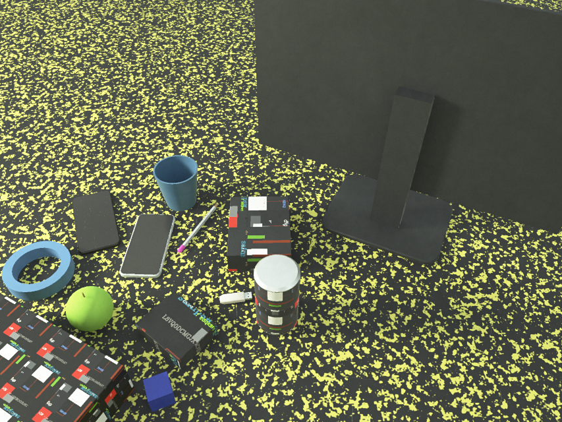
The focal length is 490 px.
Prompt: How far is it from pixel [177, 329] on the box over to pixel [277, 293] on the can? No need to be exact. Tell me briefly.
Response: It comes to 17cm.

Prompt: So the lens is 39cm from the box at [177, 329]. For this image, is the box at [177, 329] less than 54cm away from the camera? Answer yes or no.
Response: yes

